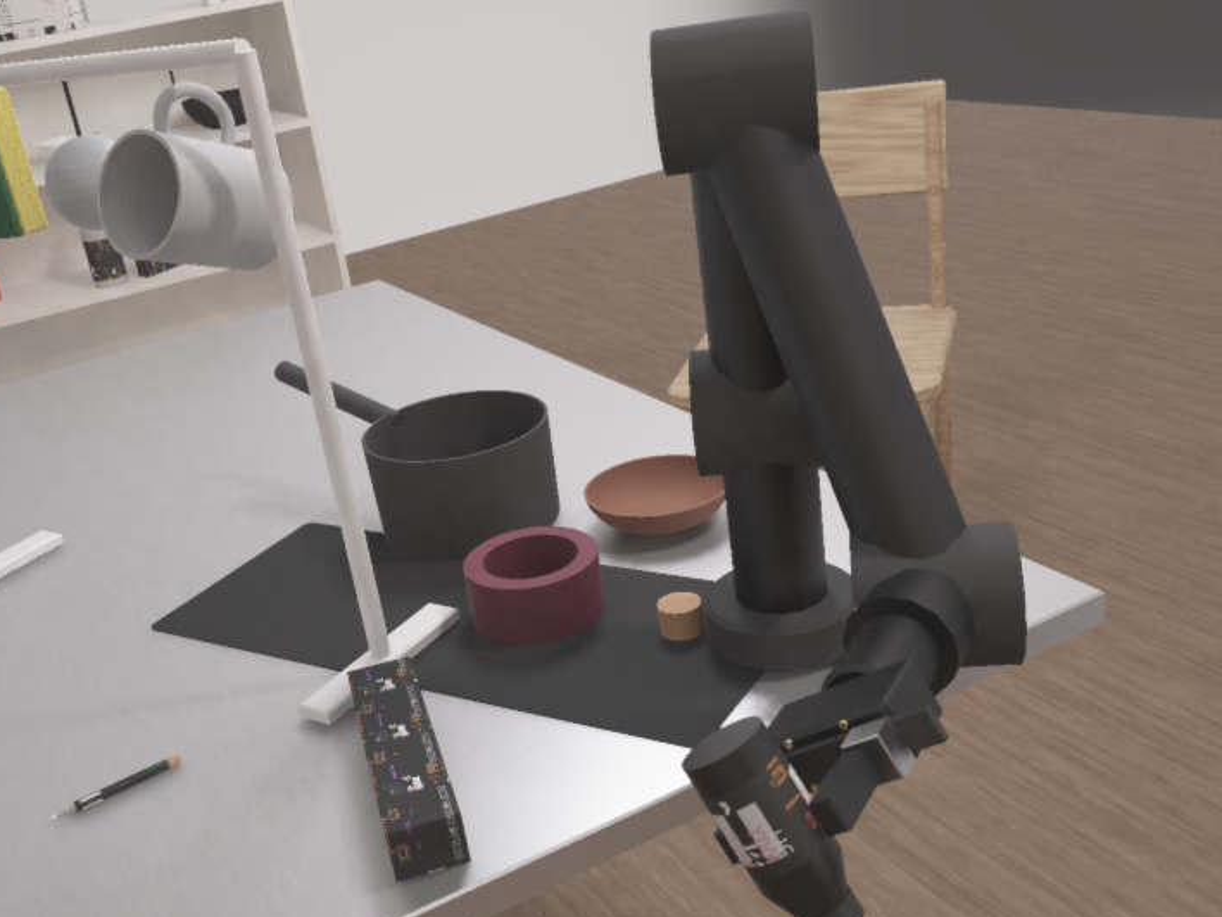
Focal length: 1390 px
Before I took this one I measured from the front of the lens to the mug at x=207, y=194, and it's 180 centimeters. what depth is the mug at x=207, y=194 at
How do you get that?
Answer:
Distance ≈ 180.0 cm (your figure)
There's nothing to calculate: the depth is 180.0 cm.
